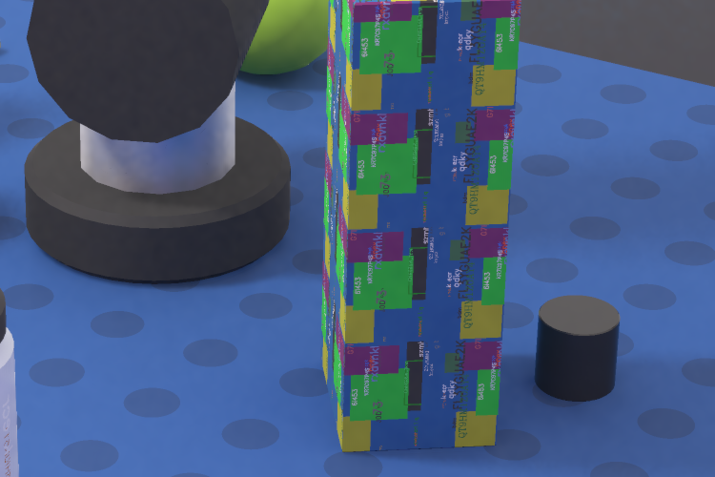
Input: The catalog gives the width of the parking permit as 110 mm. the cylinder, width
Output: 34 mm
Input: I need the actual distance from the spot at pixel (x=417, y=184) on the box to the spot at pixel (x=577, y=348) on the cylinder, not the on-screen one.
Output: 128 mm
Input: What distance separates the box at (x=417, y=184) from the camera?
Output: 1095 mm
